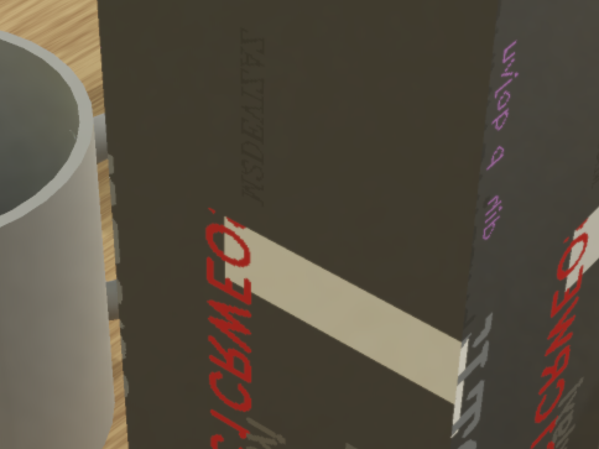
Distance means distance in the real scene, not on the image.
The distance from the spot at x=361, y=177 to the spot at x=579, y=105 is 3 cm.
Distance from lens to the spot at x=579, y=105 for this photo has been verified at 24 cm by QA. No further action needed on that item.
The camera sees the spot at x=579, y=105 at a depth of 24 cm.
